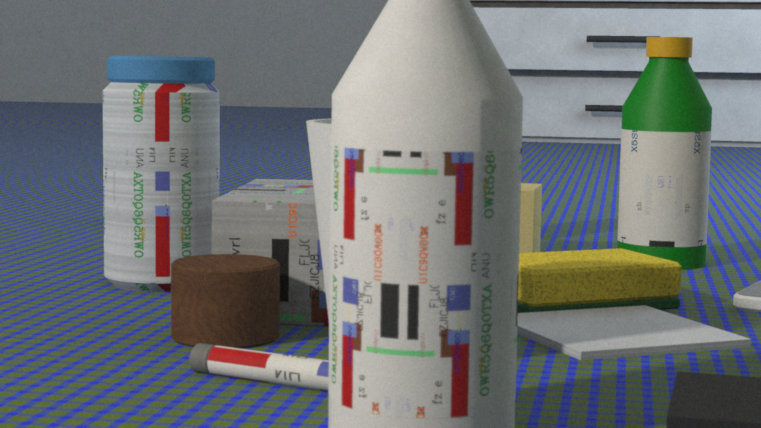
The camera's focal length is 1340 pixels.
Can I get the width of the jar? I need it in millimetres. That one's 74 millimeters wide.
74 millimeters.
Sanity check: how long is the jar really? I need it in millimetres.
150 millimeters.
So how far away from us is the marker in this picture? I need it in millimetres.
618 millimeters.
